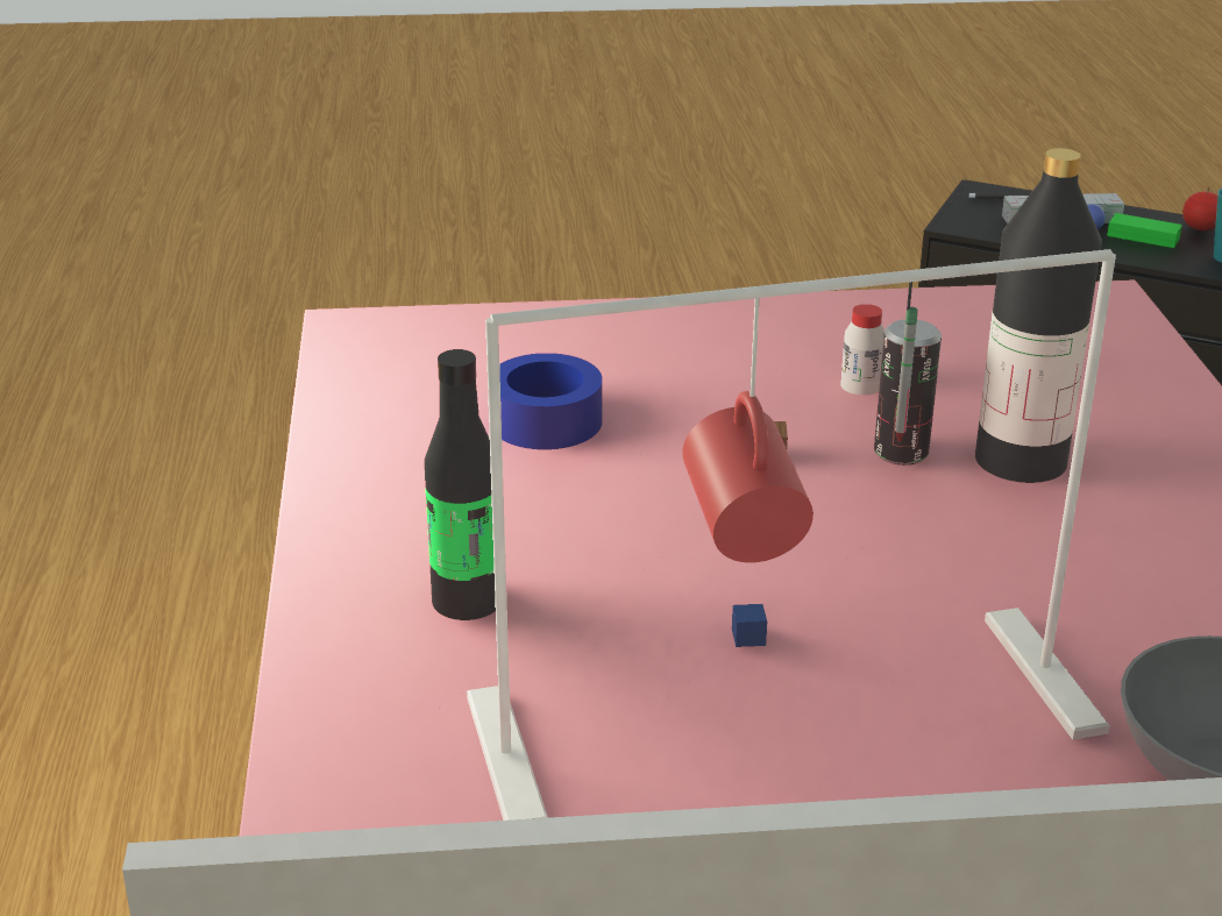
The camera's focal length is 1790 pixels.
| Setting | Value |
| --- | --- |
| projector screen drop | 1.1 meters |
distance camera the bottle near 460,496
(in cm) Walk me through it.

Actual size ≈ 5.3 cm
Opposite edges: (425, 486), (490, 483)
Size in pixels = √((490 − 425)² + (486 − 483)²) = 65 px
Distance from the camera = focal length × actual size ÷ size in pixels = 1790 × 5.3 ÷ 65 = 146.0 cm
